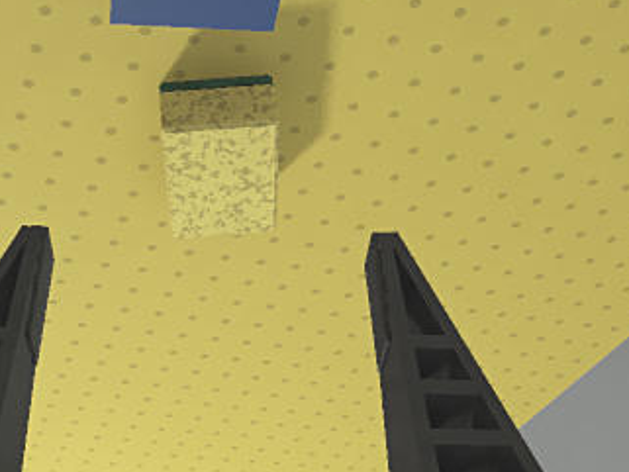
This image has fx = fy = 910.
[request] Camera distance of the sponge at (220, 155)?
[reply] 438 millimetres
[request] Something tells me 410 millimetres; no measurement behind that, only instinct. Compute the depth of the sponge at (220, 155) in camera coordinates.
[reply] 438 millimetres
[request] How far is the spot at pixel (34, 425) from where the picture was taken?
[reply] 708 millimetres
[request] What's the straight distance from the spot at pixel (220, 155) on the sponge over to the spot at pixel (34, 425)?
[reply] 371 millimetres
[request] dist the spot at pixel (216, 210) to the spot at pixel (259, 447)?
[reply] 368 millimetres
